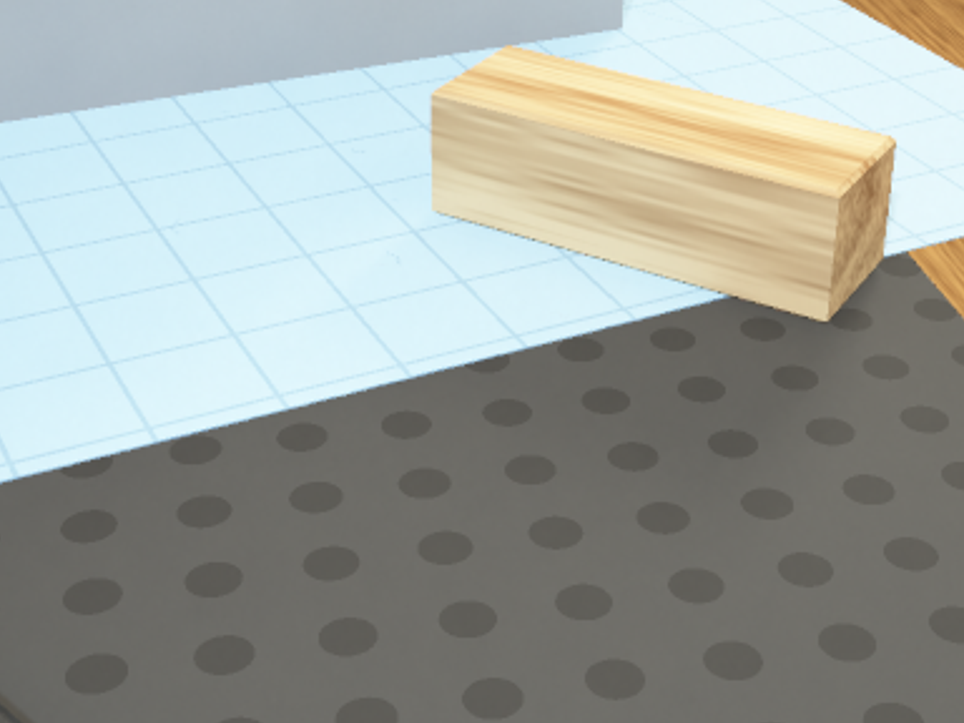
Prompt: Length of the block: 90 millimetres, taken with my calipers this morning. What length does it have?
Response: 90 millimetres

